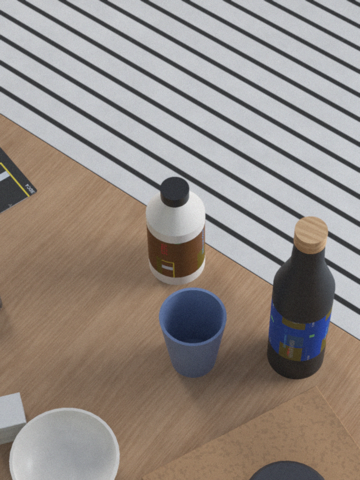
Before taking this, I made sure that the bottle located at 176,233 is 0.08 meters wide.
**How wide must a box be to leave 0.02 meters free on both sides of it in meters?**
That comes to 0.12 meters.

